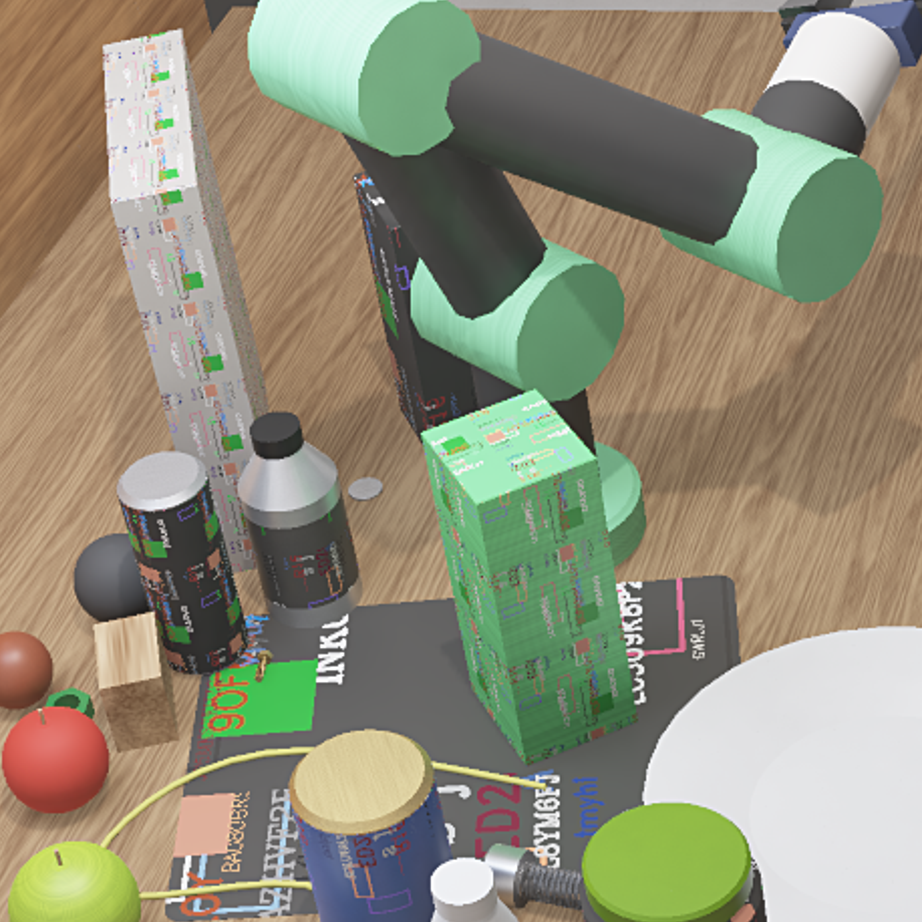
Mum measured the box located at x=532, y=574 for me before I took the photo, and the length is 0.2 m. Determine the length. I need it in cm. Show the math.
True size ≈ 20.0 cm (as stated)
There's nothing to calculate: the length is 20.0 cm.
